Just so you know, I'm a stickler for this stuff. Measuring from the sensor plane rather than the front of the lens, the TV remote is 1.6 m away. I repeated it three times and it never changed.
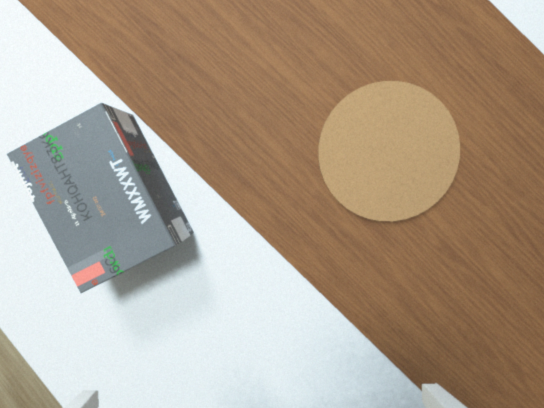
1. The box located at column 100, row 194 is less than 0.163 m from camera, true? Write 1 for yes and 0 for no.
0
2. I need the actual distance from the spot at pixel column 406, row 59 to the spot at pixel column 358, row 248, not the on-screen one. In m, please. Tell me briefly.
Around 0.135 m, point to point.
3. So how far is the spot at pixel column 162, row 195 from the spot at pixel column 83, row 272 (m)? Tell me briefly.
Roughly 0.067 m in a straight line.
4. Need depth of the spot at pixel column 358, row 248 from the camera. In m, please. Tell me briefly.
It's about 0.316 m away.
